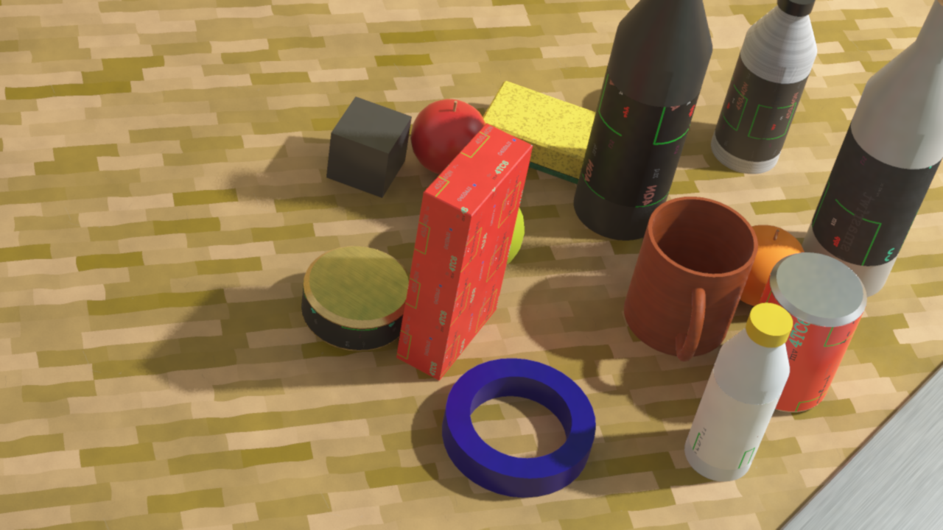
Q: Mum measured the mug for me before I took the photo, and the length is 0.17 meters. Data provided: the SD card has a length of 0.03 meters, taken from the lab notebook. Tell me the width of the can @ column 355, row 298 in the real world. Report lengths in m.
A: about 0.1 meters
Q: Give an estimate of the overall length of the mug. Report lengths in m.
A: 0.17 meters
